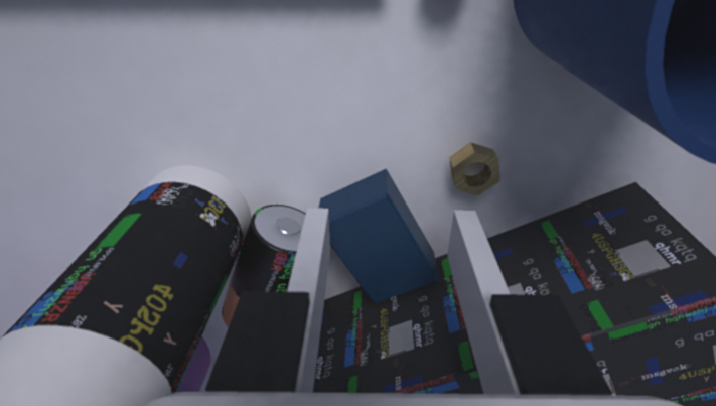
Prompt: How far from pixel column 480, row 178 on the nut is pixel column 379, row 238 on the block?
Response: Roughly 53 millimeters.

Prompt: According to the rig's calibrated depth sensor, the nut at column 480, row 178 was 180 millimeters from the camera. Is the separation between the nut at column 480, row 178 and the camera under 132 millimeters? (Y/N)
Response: N.

